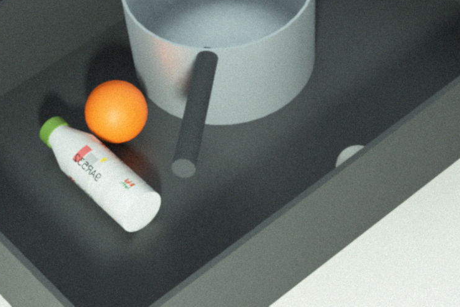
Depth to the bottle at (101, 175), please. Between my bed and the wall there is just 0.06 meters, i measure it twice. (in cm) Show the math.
True span ≈ 4.6 cm
Endpoints: (82, 189), (114, 154)
Span in the image = sqrt((114 - 82)^2 + (189 - 154)^2) = 47 px
Focal length ≈ 1540 px
Distance = focal length * true span / span in the image = 1540 * 4.6 / 47 = 150.7 cm
